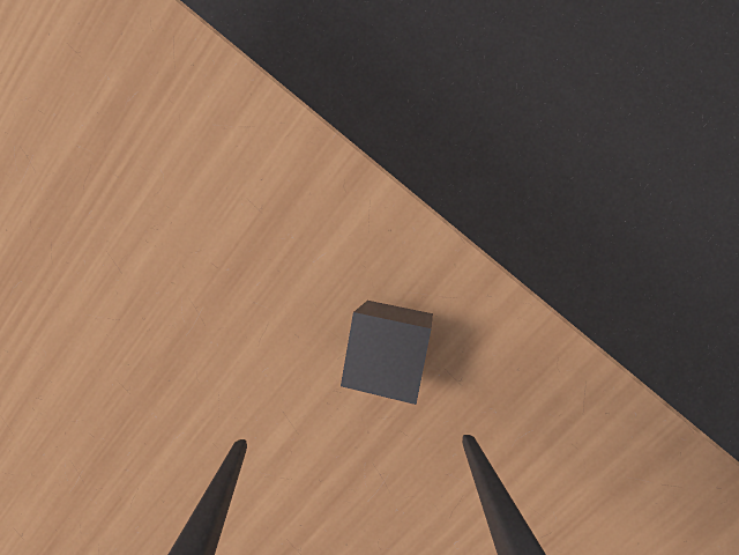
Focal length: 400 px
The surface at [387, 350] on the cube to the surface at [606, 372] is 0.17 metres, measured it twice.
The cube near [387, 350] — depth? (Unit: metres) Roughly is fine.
Around 0.27 metres

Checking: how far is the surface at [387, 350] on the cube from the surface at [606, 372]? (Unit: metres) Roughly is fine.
0.17 metres

